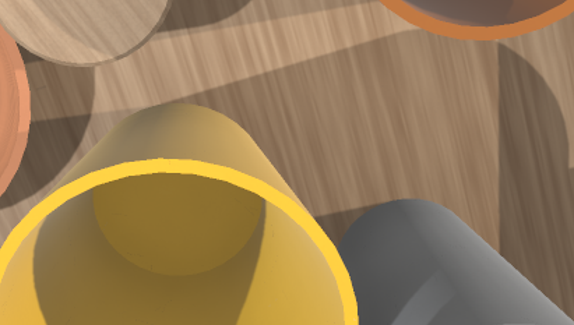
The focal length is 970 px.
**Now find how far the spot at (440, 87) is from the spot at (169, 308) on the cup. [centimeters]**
10.7

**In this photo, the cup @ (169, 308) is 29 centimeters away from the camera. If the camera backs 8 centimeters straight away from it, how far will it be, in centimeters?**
37

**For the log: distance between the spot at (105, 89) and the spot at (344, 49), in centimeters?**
7.3

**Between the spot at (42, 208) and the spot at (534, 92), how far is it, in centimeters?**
16.7

